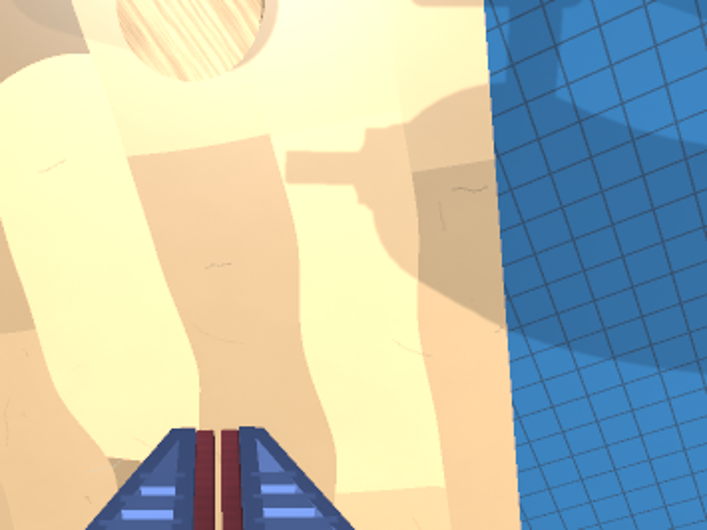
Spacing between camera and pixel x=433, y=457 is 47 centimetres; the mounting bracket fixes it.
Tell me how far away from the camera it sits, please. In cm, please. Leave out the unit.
47

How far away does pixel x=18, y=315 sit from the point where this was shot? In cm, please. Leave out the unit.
40.8

